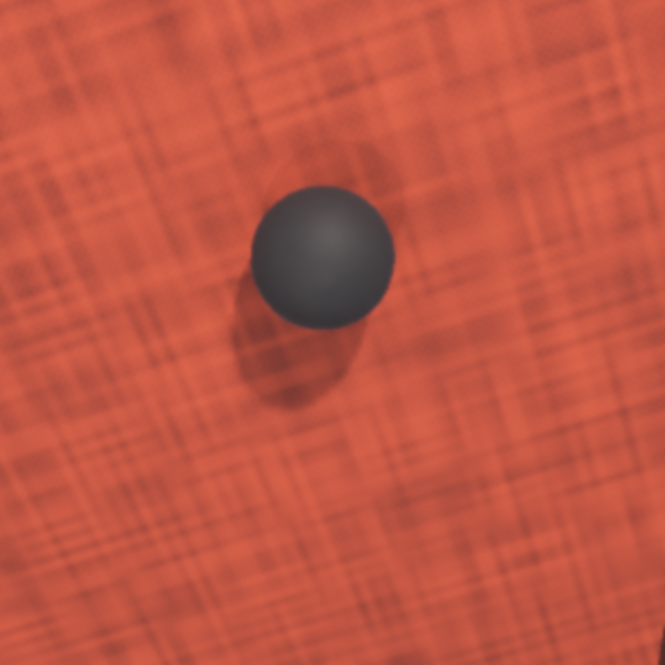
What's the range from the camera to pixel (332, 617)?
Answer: 33 cm
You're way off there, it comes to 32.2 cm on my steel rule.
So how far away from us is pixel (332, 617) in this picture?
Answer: 32.2 cm
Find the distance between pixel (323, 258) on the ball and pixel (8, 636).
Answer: 18.5 cm
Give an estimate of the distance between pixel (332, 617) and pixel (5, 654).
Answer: 11.2 cm
